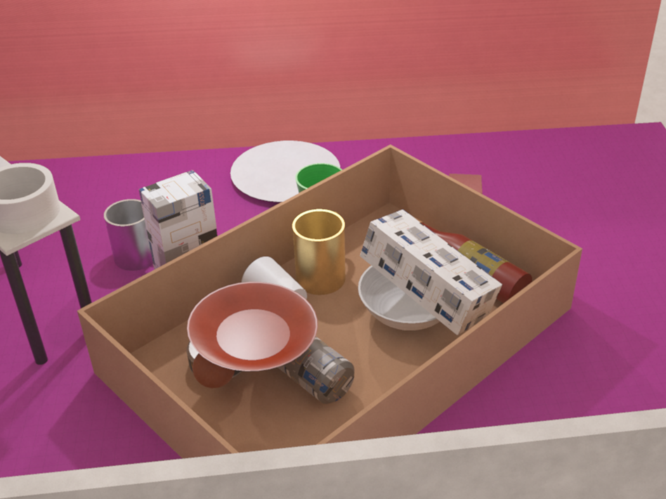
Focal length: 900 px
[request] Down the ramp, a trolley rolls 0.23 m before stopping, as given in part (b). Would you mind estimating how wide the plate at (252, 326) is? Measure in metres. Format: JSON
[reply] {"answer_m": 0.17}
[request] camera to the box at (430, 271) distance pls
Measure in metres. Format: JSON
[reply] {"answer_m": 1.27}
